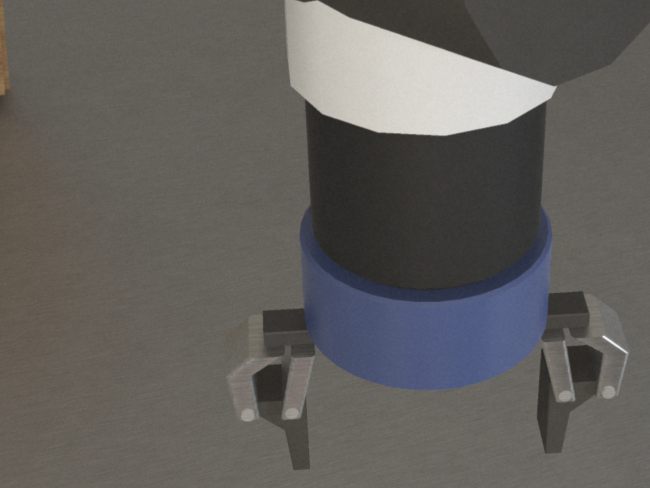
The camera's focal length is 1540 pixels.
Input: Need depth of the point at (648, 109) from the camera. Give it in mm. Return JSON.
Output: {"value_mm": 1850}
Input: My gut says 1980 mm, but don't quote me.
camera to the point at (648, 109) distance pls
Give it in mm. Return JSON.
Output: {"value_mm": 1850}
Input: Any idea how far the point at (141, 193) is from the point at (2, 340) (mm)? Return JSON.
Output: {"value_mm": 321}
